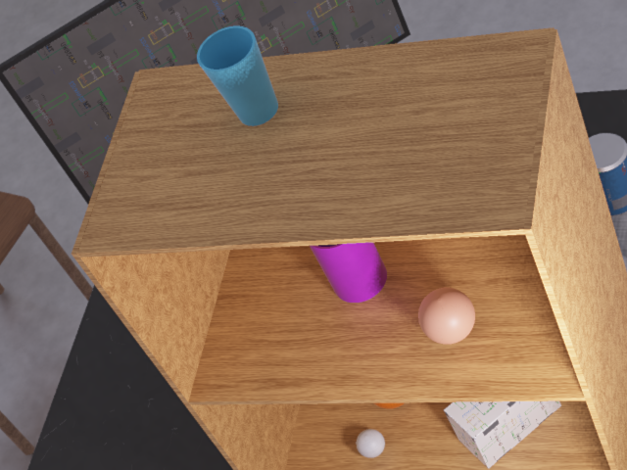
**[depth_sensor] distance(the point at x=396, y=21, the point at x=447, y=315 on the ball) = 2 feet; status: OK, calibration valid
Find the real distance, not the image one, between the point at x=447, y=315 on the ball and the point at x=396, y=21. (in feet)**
It comes to 2 feet.

